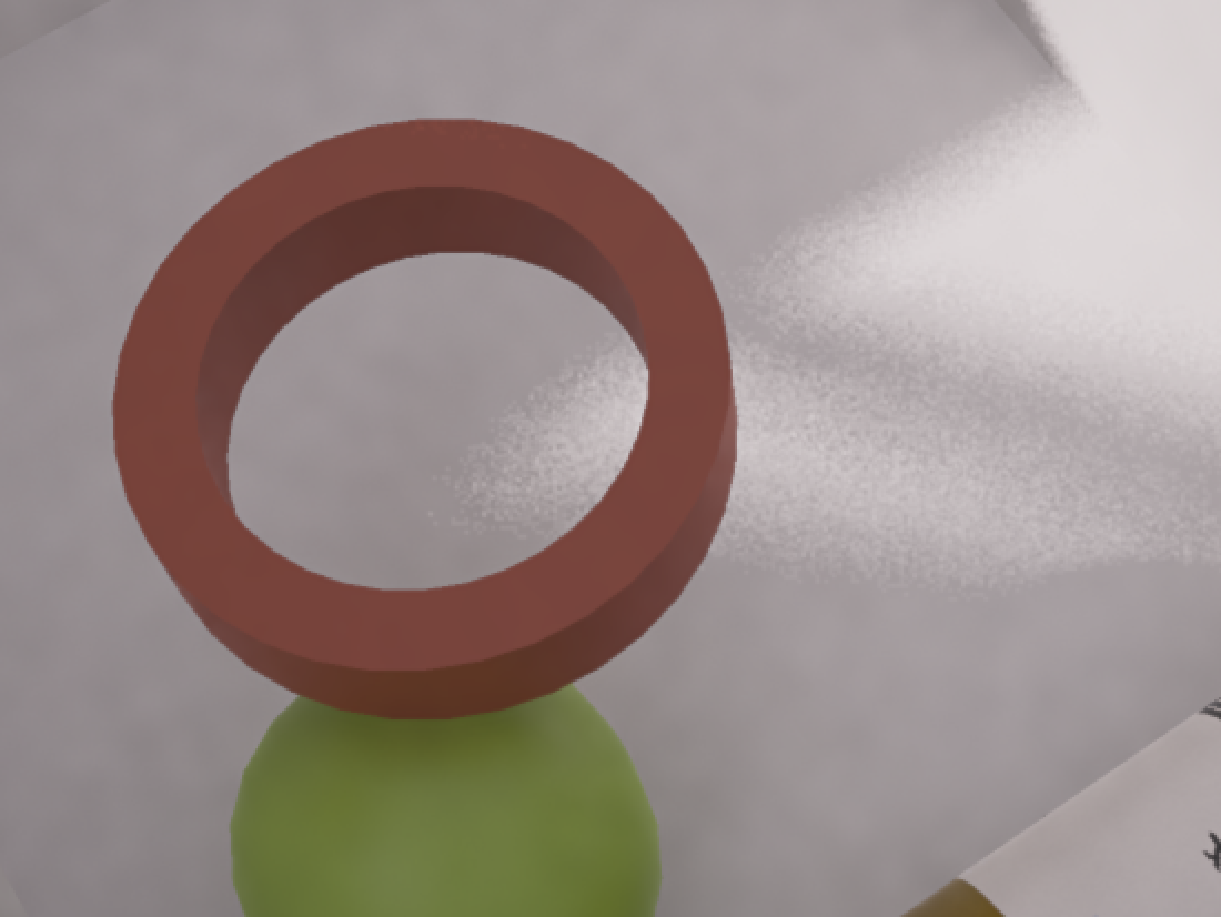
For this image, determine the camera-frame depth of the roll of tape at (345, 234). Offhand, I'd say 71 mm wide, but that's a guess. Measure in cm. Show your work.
Actual size ≈ 10.2 cm
Edge pixels: (155, 556), (709, 279)
Apparent size = √((709 - 155)² + (556 - 279)²) = 619 px
Focal length ≈ 2640 px
Distance = focal length × actual size / apparent size = 2640 × 10.2 / 619 = 43.5 cm
